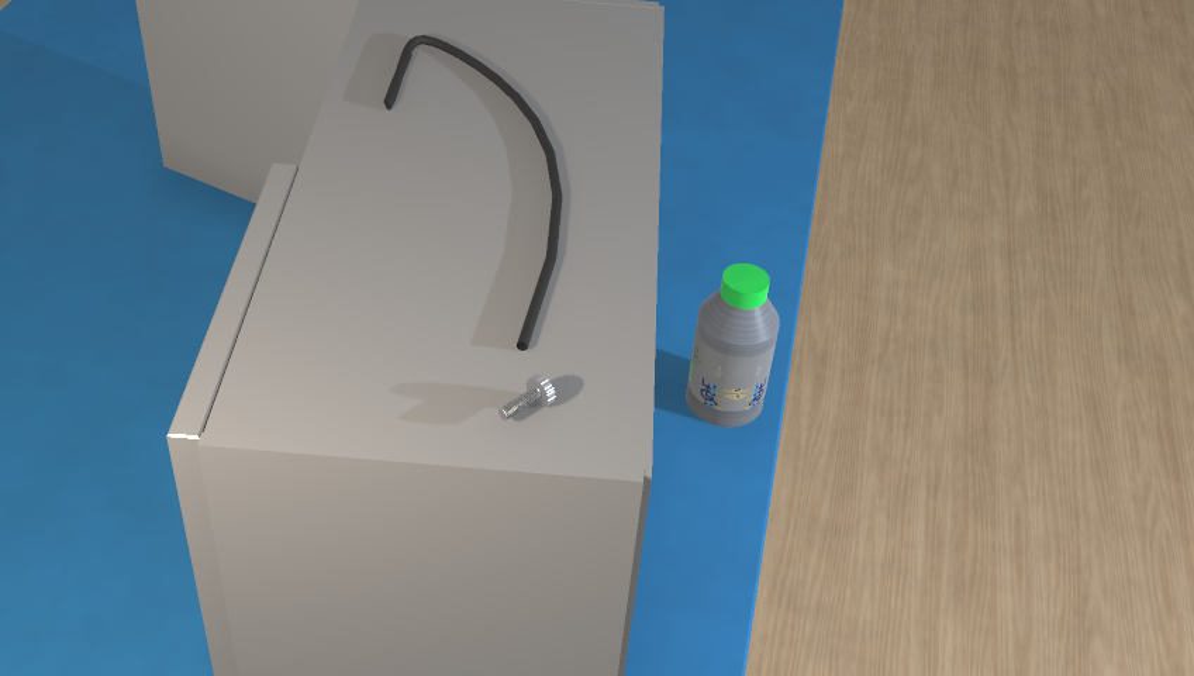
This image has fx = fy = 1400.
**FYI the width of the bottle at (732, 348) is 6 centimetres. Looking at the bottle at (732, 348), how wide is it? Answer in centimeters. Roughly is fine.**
6 centimetres

